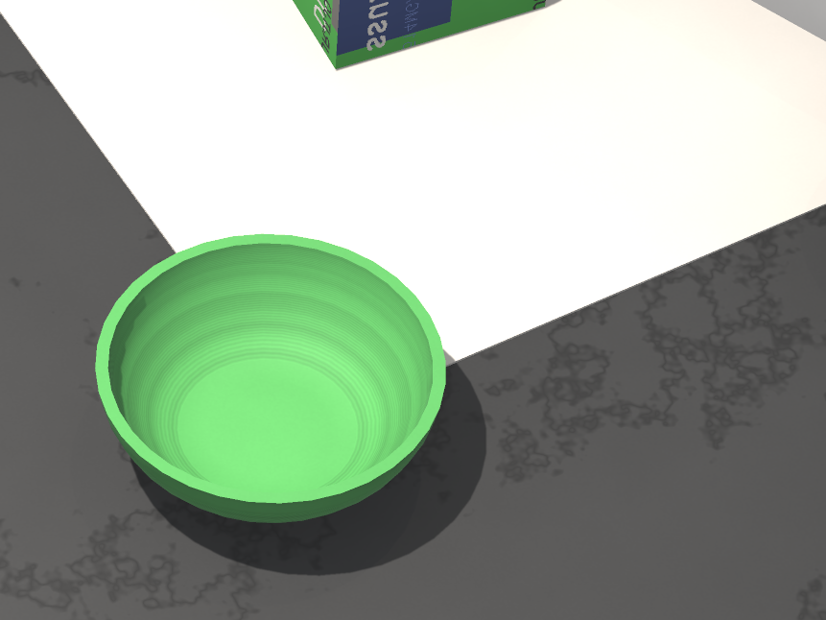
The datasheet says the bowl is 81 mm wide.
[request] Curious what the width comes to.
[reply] 81 mm
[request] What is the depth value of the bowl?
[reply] 969 mm
